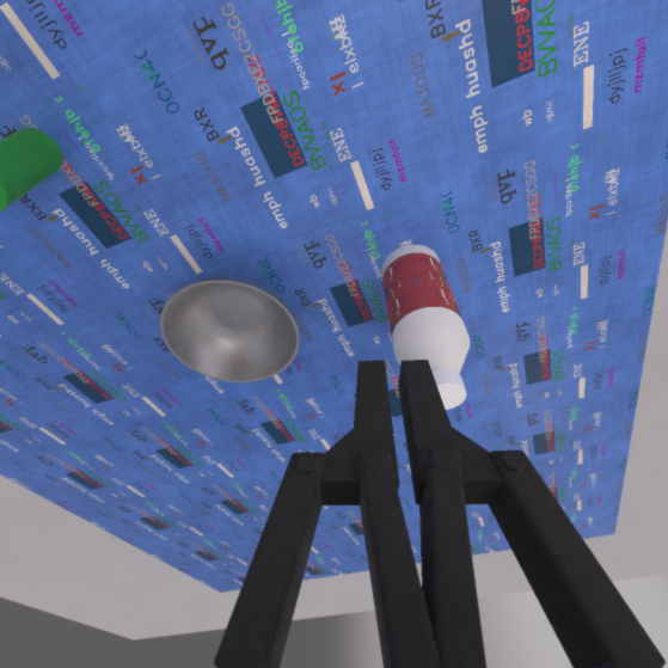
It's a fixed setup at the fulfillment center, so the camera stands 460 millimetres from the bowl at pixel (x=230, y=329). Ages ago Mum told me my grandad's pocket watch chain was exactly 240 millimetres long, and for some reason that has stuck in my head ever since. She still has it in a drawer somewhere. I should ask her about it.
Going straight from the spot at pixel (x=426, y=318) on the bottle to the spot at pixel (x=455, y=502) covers 240 millimetres.
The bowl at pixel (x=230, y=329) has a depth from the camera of 460 millimetres.
